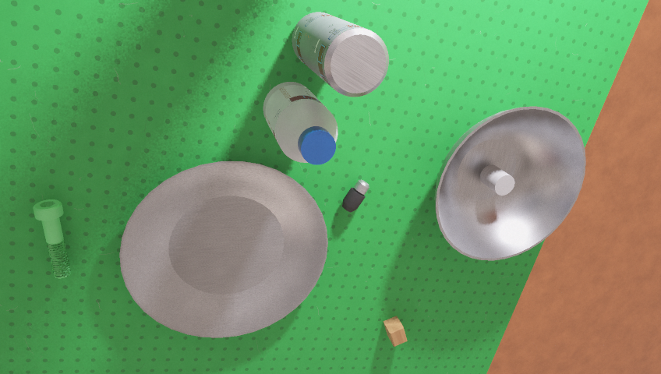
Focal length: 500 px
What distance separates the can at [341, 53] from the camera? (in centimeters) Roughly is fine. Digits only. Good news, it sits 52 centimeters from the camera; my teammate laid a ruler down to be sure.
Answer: 52
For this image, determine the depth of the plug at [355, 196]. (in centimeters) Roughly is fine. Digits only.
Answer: 78
